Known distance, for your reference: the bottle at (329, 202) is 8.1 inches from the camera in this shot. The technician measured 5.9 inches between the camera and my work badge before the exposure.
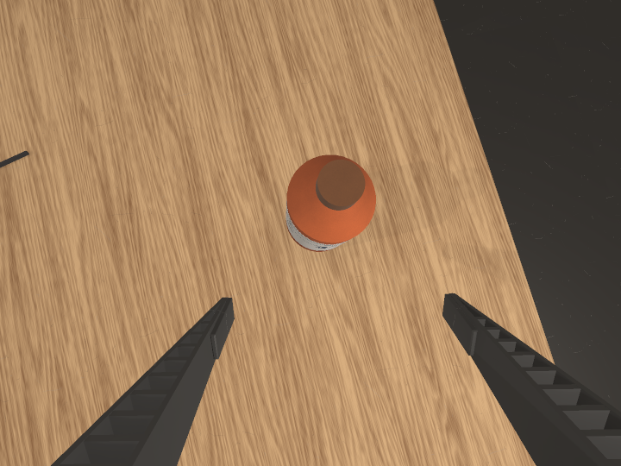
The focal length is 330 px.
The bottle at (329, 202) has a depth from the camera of 8.1 inches.
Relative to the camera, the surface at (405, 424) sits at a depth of 12.7 inches.
